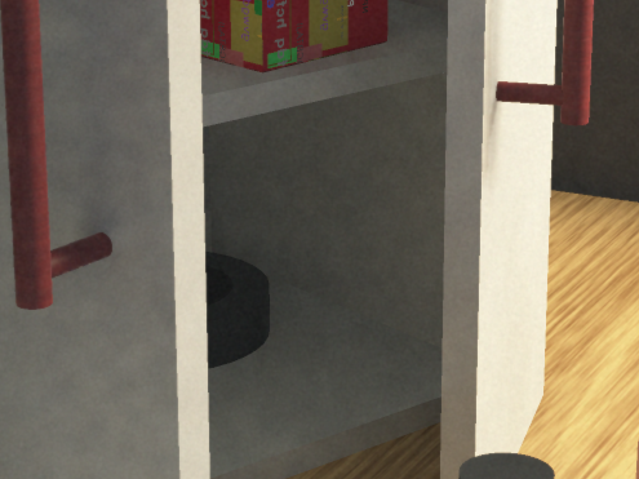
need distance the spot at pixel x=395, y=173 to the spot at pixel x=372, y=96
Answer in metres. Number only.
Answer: 0.039
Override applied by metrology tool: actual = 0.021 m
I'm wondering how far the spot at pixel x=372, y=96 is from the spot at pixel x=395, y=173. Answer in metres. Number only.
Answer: 0.021
